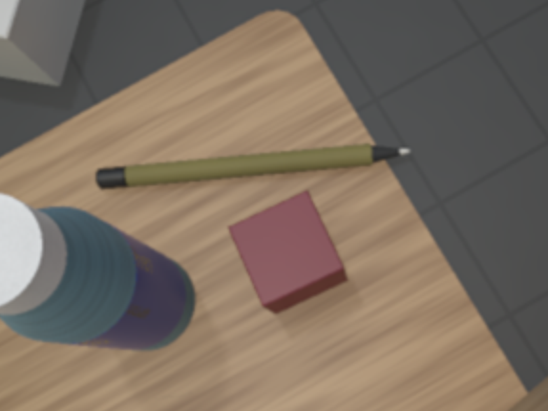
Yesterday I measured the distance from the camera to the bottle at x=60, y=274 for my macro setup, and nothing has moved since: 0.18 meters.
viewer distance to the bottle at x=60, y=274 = 0.18 meters
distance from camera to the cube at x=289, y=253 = 0.247 meters
